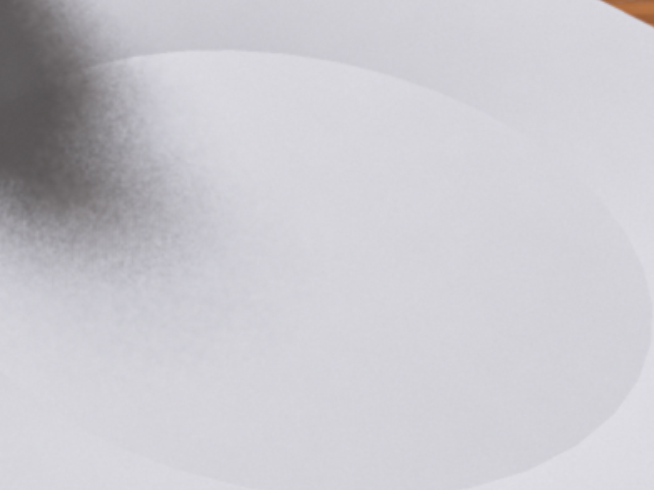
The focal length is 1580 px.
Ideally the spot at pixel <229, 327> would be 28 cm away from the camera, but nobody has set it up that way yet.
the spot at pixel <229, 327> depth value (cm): 26.9
